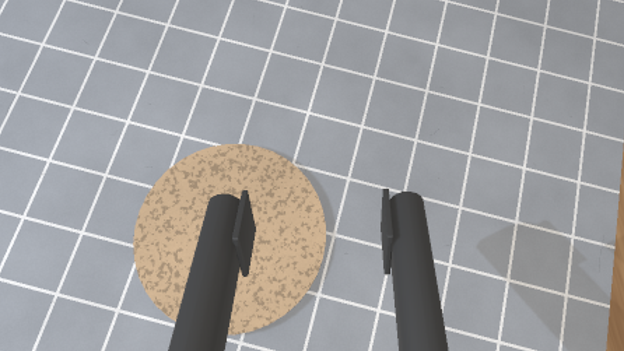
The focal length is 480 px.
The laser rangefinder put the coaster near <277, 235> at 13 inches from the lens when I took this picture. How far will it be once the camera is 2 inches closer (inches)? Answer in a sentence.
Going by the figure you gave, it's 11 inches.
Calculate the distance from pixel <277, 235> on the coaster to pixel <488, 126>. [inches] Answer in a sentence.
I get 7 inches.
